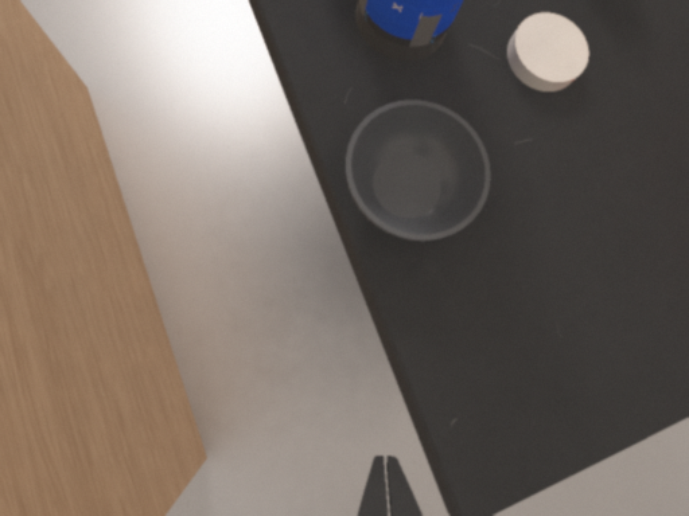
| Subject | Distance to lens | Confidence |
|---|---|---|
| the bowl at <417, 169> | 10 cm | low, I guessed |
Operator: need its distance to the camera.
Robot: 28 cm.
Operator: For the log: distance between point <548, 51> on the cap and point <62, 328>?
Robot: 50.1 cm.
